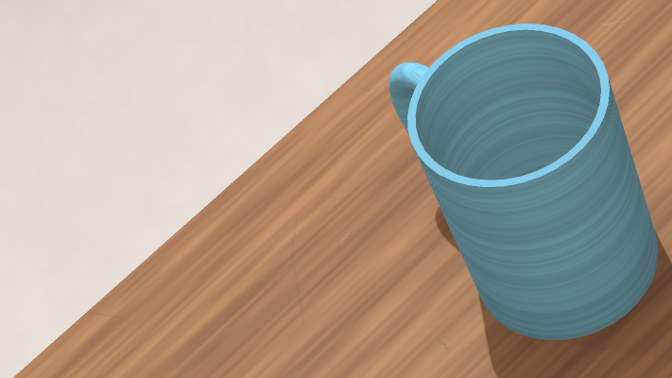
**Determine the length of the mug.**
around 12.3 centimeters

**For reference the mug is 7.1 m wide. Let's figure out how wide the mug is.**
It looks closer to 7.1 centimeters, so I'd double-check that 7.1 m.

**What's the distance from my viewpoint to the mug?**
around 67.3 centimeters

